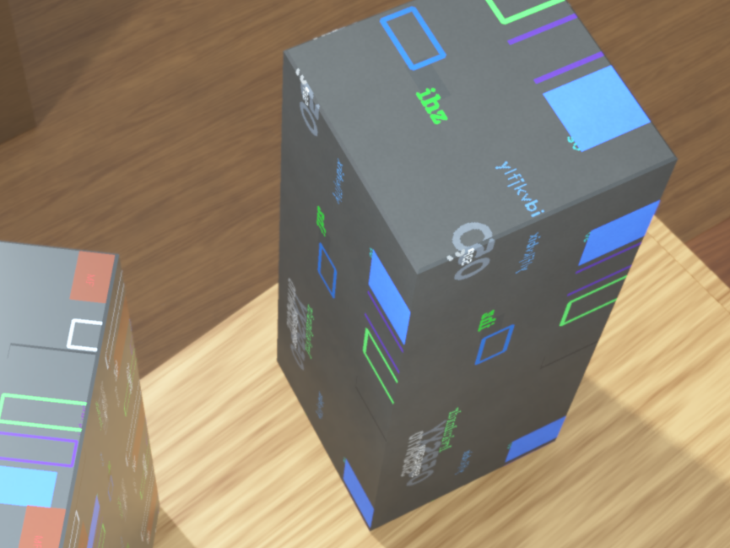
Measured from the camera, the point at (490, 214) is 38.4 cm away.
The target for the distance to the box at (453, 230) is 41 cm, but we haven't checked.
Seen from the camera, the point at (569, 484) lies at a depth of 55.3 cm.
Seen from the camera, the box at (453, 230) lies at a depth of 38.1 cm.
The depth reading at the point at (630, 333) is 58.2 cm.
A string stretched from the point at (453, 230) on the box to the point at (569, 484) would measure 19.7 cm.
